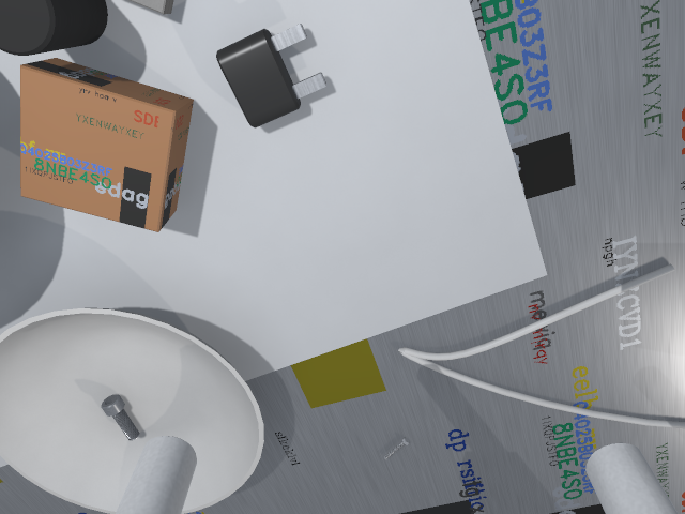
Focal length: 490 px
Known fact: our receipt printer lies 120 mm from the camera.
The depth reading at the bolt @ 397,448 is 346 mm.
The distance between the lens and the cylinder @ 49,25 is 179 mm.
